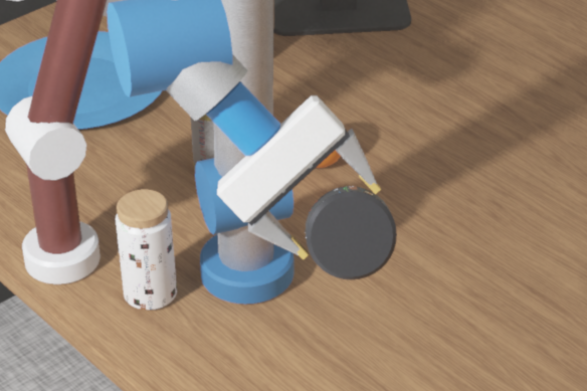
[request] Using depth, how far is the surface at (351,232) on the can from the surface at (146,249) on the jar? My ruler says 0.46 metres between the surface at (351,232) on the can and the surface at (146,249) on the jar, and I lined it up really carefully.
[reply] 0.46 metres, going by the figure you gave.
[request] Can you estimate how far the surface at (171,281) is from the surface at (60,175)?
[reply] 0.2 metres
